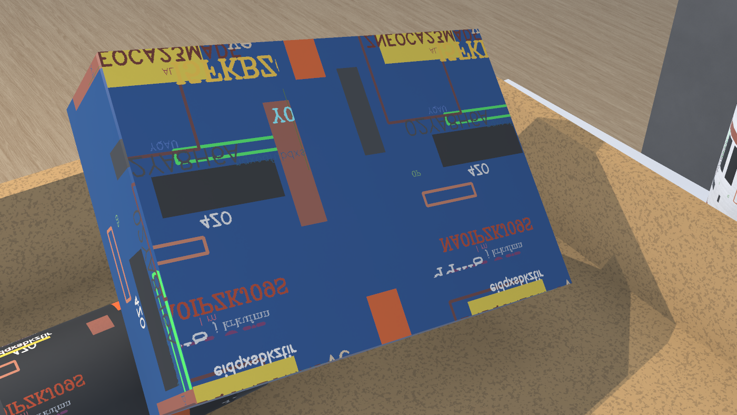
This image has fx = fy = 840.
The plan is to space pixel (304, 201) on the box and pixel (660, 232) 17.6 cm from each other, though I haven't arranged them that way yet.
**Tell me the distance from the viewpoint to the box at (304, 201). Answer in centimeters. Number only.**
36.1

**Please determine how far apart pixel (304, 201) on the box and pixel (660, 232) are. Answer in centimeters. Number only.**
21.2

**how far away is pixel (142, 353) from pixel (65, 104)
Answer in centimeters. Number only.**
232.2

